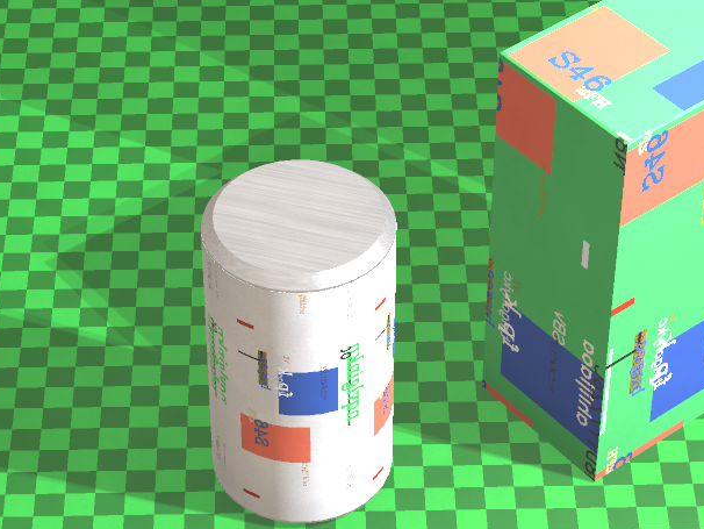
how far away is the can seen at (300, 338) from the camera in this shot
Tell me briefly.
Somewhere near 84.3 cm.
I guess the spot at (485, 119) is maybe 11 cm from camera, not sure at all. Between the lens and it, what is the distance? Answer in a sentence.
It's about 108.1 cm away.
